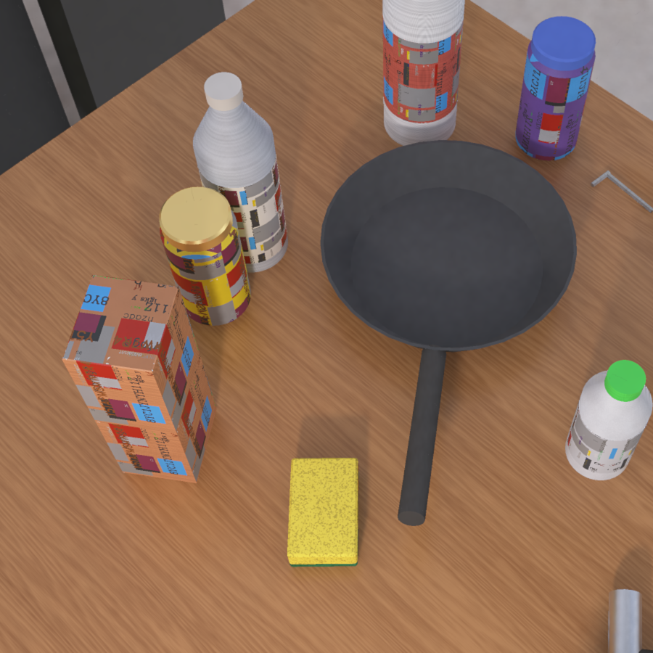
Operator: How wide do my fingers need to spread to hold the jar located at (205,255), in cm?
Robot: It's about 6.3 centimeters across.
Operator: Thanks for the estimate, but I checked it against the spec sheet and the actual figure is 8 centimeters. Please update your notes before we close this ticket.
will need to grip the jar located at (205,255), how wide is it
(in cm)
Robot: 8 centimeters
